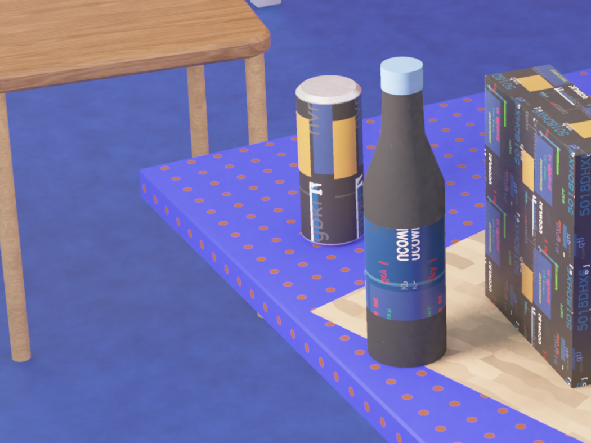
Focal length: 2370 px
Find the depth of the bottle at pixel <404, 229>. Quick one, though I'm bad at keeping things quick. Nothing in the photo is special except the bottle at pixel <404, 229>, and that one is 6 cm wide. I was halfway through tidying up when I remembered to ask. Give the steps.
Physical size ≈ 6.0 cm, as given
Opposite edges: (364, 213), (445, 211)
Size in pixels = √((445 - 364)² + (213 - 211)²) = 81 px
Distance = focal length · physical size / size in pixels = 2370 · 6.0 / 81 = 175.6 cm
